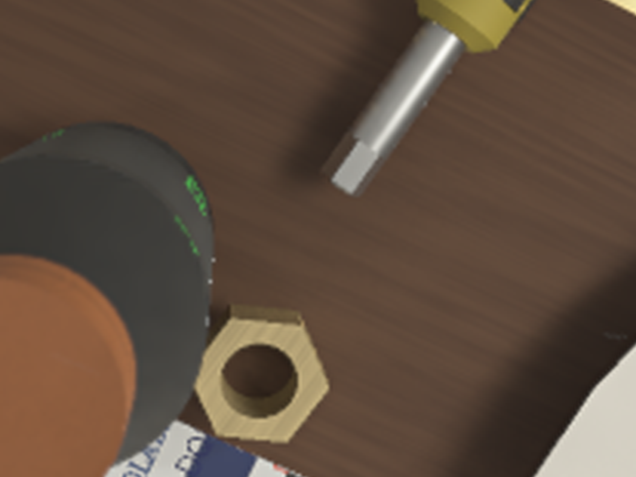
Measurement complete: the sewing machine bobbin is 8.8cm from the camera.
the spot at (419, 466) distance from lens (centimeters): 25.5
